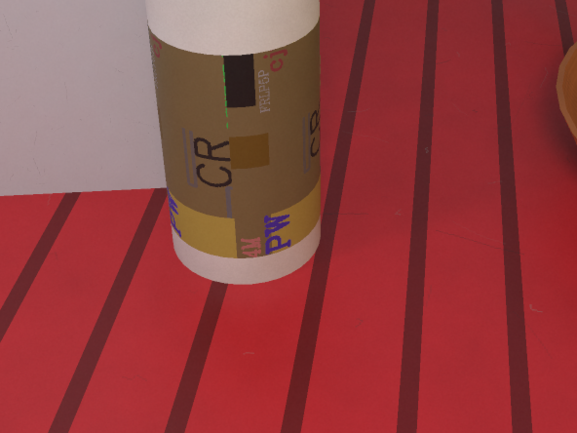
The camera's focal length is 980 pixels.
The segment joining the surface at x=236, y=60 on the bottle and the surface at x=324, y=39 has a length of 25 centimetres.
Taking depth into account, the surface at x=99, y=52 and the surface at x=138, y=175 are 7 centimetres apart.
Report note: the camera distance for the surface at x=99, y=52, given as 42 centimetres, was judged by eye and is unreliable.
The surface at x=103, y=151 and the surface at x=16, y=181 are 5 centimetres apart.
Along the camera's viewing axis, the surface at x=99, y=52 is 44 centimetres out.
